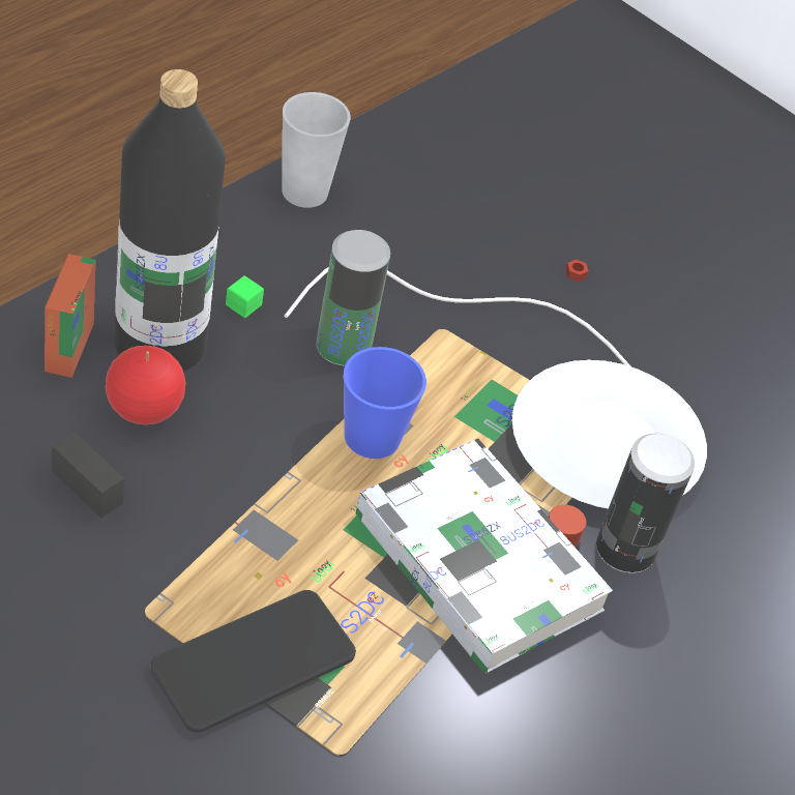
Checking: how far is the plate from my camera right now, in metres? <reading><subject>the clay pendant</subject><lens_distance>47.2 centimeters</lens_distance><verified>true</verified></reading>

1.66

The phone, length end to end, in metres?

0.16

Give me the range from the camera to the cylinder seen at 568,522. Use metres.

1.56

